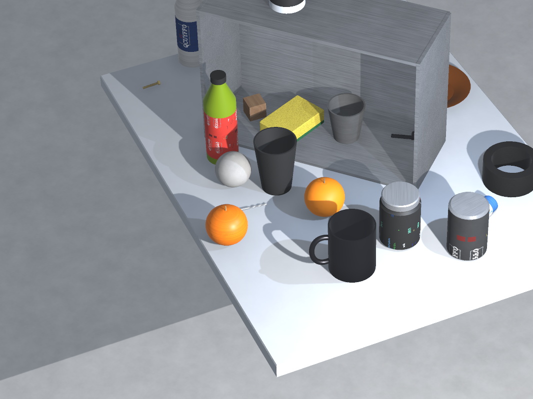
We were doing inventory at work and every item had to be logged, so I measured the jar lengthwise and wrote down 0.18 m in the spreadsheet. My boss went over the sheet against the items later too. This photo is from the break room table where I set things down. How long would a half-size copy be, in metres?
0.09 m
